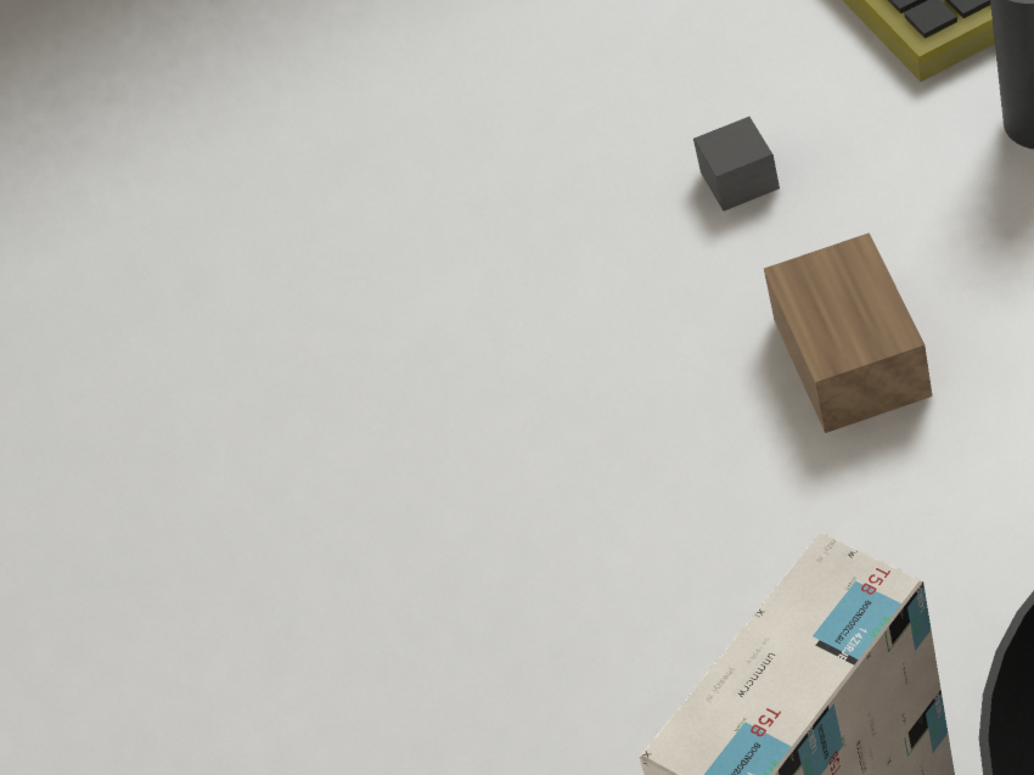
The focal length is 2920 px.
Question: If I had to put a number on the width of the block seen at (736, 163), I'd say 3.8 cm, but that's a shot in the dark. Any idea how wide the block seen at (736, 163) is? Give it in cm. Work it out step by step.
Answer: Distance ≈ 117.1 cm
Edge pixels: (703, 176), (769, 150)
Span in pixels = sqrt((769 - 703)^2 + (176 - 150)^2) = 71 px
Real span = distance * span in pixels / focal length = 117.1 * 71 / 2920 = 2.8 cm
